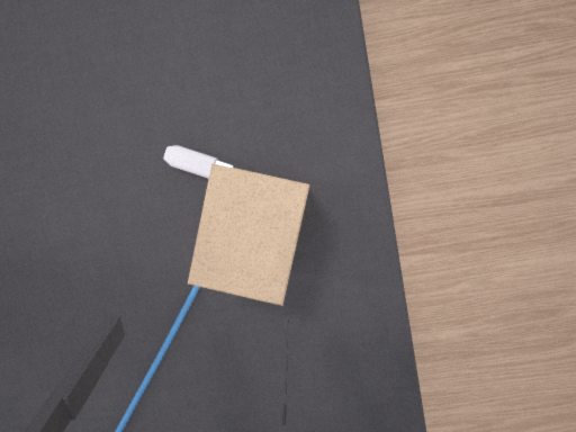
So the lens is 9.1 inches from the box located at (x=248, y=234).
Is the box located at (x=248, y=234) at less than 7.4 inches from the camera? no
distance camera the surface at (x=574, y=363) roughly 45.8 inches
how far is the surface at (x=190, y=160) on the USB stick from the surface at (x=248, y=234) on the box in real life roughly 5 inches
